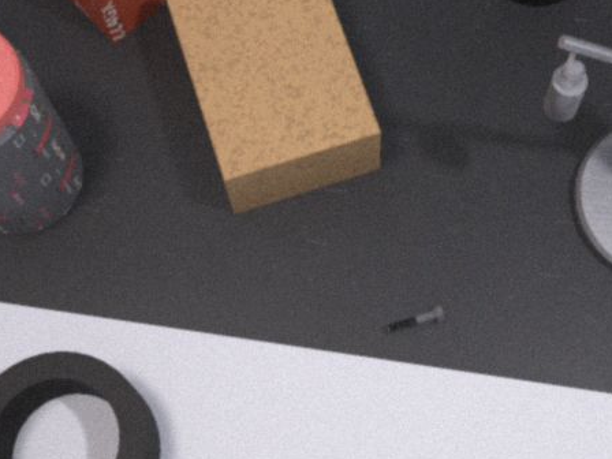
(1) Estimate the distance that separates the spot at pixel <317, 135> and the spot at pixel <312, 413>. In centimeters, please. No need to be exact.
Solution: Just about 18 centimetres.
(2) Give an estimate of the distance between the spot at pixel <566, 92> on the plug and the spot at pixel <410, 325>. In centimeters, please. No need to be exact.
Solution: Around 21 centimetres, point to point.
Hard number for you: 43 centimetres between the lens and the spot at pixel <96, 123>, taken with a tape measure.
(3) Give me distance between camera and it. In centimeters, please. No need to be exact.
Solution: The stated value is 43 centimetres.
